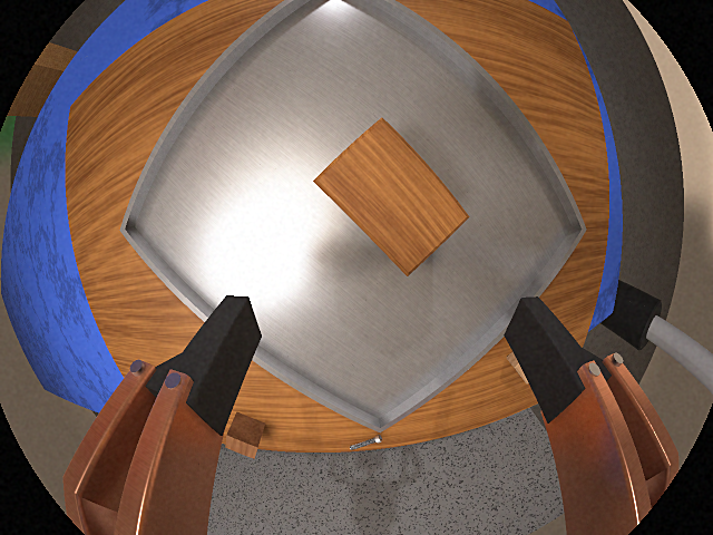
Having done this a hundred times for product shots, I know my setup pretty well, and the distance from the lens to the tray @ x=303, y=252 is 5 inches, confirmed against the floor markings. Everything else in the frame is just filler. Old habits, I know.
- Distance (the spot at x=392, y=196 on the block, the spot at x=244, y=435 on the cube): 8 inches.
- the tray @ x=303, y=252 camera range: 5 inches.
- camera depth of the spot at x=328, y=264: 5 inches.
